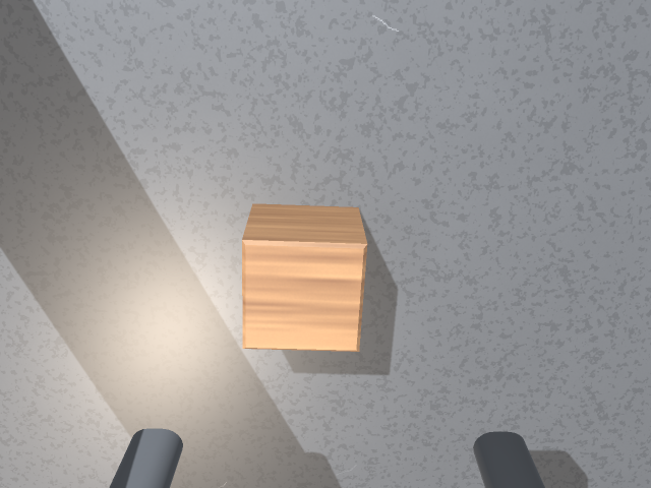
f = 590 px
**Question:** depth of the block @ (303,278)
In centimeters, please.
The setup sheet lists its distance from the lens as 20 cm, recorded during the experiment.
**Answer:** 20 cm

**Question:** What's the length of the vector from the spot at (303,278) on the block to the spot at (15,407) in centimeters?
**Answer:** 16 cm

